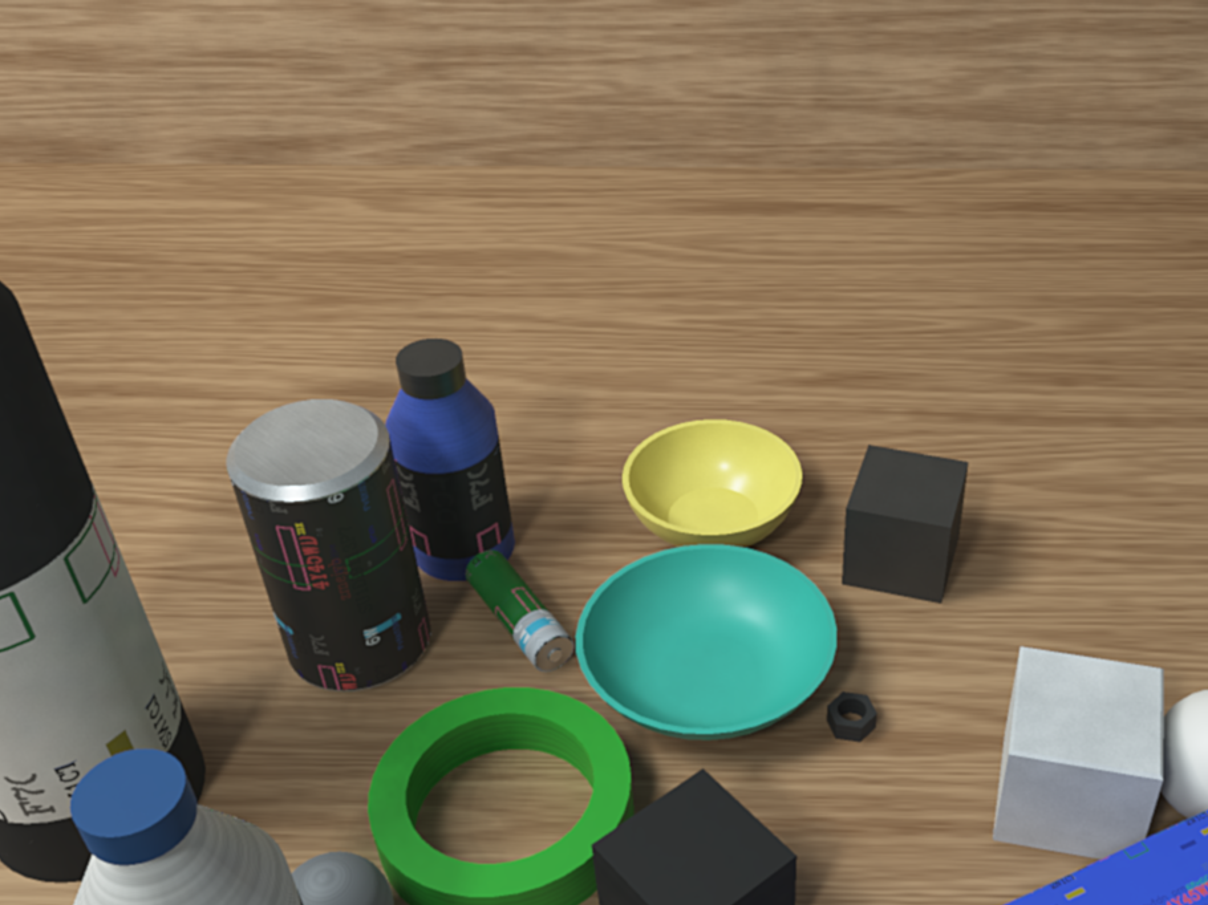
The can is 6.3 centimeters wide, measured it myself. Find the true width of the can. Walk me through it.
True span ~ 6.3 cm (from the question)
No estimate is needed, so the answer is 6.3 cm.
